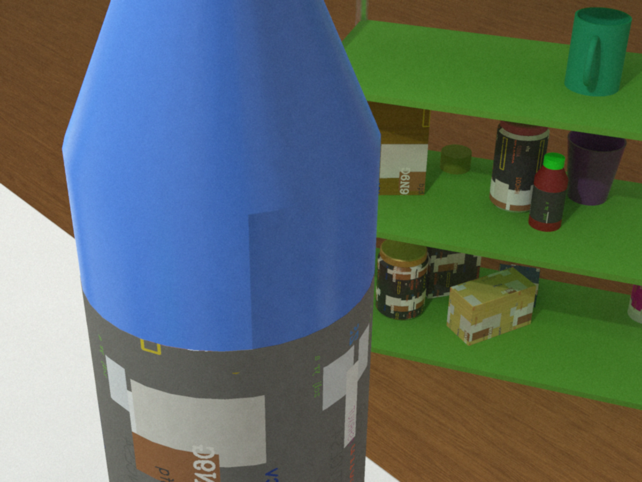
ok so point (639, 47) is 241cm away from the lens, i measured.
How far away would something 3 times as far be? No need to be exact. That would be 723cm.
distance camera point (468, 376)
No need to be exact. The camera is 135cm from point (468, 376).
